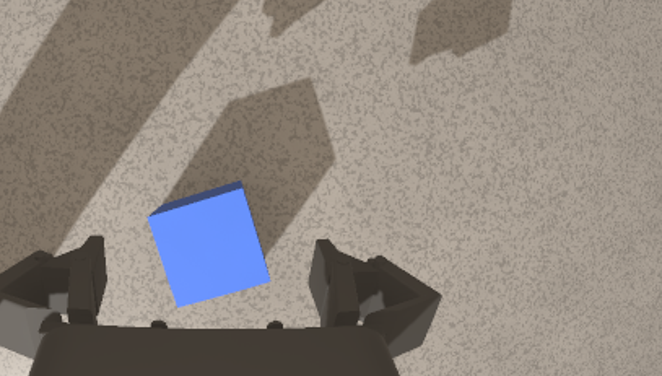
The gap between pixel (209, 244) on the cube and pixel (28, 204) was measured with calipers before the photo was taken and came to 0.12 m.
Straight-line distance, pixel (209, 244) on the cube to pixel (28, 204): 0.12 m.
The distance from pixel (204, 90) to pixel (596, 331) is 0.331 m.
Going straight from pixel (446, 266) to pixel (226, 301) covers 0.134 m.
